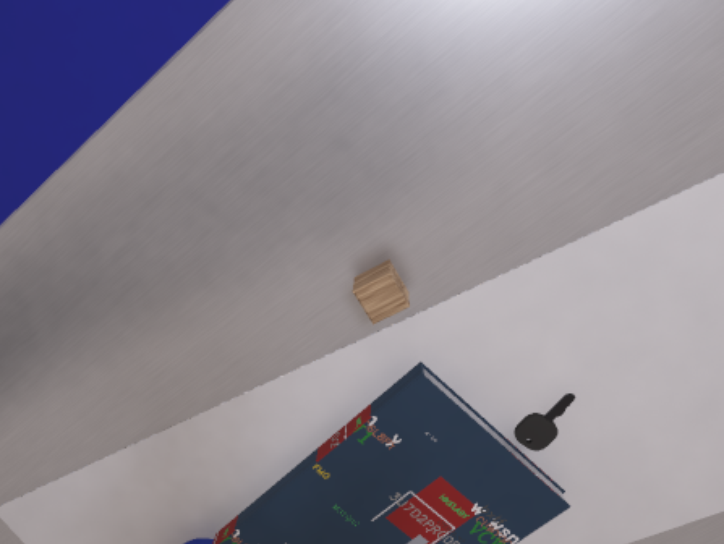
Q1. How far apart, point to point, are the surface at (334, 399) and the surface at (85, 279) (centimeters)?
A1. 18.4

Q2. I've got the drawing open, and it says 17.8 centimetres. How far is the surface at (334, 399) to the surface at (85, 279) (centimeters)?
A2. 17.8

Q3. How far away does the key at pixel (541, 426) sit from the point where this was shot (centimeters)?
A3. 40.9

